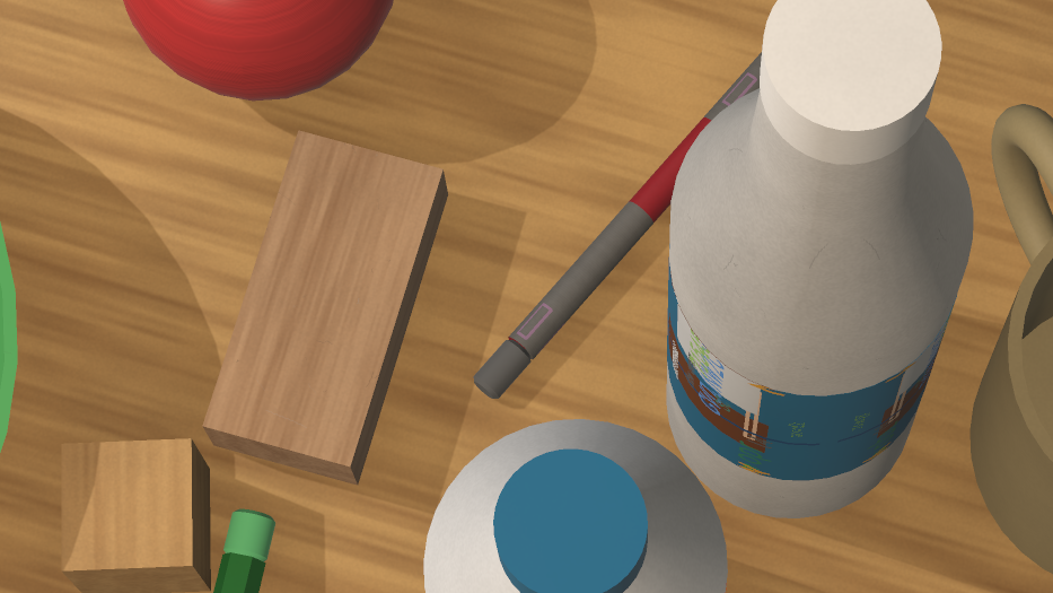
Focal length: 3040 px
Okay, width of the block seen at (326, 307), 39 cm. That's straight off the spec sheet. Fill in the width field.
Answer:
I think there's been a mix-up: it looks like 39 millimeters, not 39 cm.
